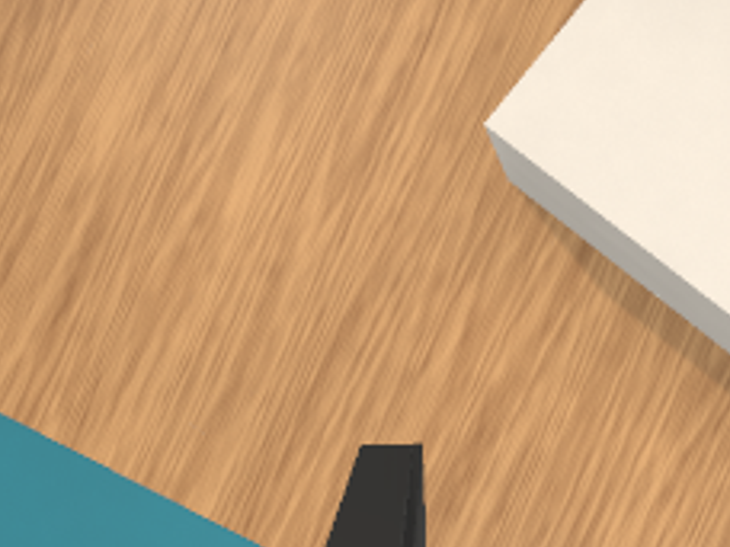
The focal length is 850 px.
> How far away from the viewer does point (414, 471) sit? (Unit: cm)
9.7
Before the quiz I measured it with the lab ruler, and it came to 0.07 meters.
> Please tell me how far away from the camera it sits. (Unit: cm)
7
